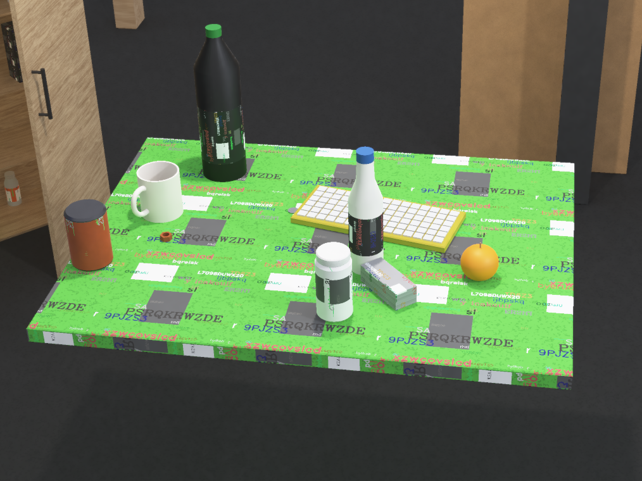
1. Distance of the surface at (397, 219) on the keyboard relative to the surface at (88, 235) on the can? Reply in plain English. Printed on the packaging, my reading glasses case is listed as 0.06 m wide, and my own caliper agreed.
Straight-line distance, the surface at (88, 235) on the can to the surface at (397, 219) on the keyboard: 0.56 m.
